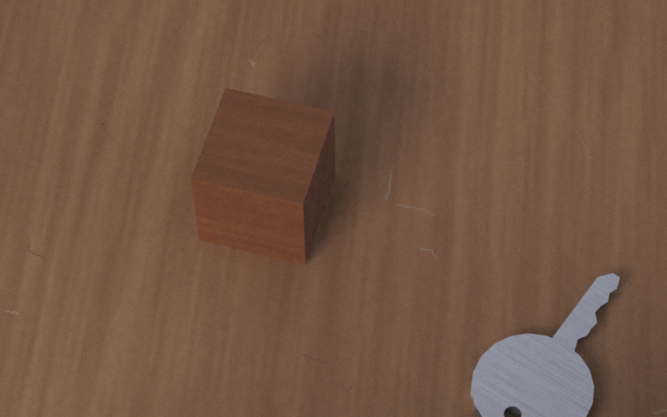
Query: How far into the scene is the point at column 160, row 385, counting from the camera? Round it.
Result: 43 cm
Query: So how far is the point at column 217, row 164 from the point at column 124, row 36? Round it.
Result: 7 cm
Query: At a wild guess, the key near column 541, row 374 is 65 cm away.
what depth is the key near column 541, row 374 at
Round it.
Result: 43 cm
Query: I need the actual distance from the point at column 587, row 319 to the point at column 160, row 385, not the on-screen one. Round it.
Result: 10 cm
